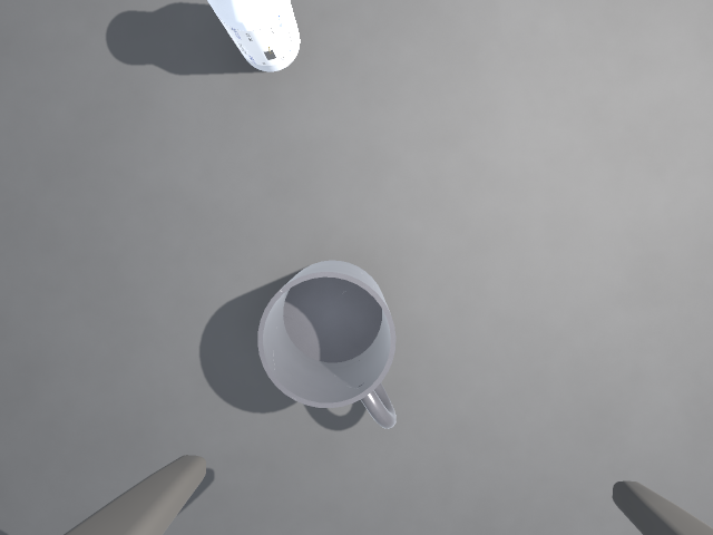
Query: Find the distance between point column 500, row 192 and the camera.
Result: About 39.7cm
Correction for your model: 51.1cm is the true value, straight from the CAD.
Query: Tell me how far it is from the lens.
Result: 51.1cm
